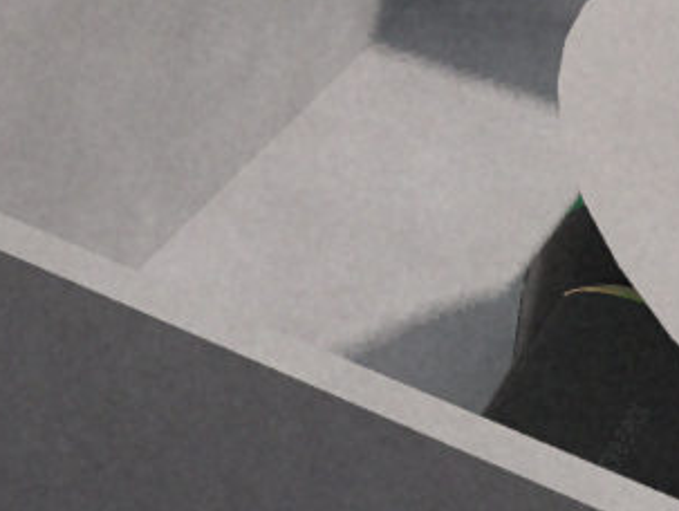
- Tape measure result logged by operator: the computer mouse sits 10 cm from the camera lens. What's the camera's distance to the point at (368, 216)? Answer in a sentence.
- That's 63.8 cm.
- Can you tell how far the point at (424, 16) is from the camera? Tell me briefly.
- 74.3 cm or so.
